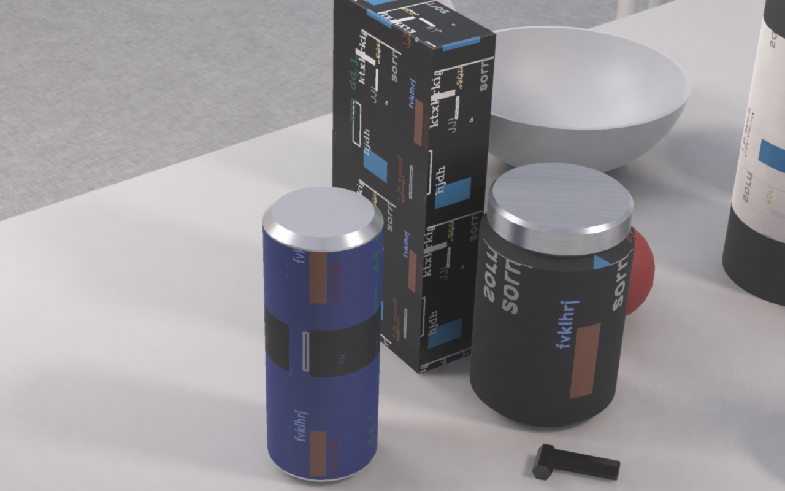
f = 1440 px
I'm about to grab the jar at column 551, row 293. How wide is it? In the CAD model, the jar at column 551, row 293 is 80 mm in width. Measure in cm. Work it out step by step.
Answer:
True span = 8.0 cm (given)
No estimate is needed, so the answer is 8.0 cm.
